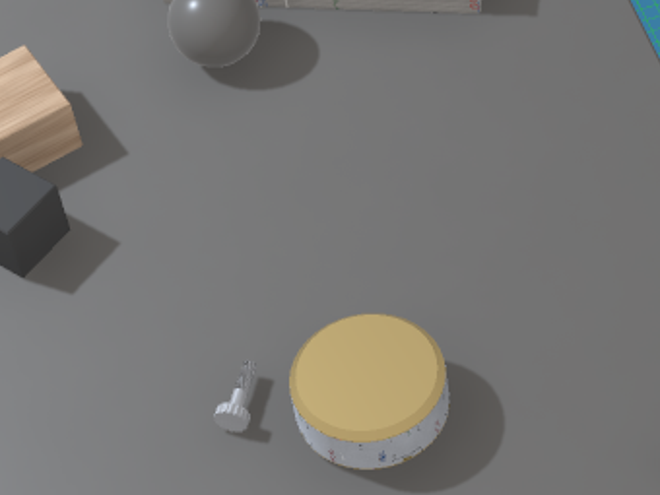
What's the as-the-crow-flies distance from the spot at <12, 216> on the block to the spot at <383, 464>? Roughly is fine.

27 centimeters

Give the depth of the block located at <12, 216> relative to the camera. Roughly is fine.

147 centimeters

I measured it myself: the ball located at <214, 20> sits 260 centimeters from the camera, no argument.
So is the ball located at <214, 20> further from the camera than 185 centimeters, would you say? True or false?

True

